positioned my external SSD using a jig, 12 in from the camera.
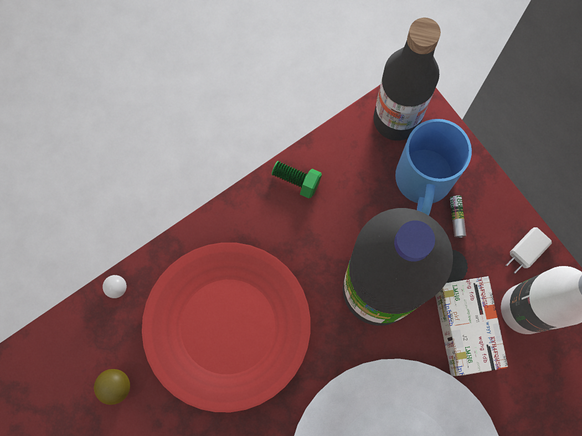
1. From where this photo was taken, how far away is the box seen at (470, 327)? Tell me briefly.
Somewhere near 31.2 in.
